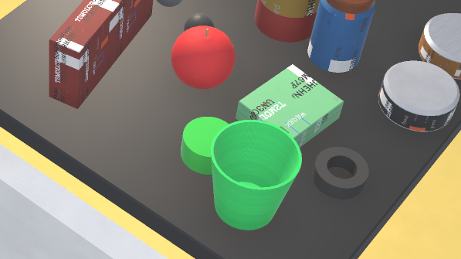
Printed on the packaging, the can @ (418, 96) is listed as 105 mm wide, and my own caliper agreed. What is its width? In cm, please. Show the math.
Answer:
Actual size: about 10.5 cm (from the question)
No estimate is needed, so the answer is 10.5 cm.
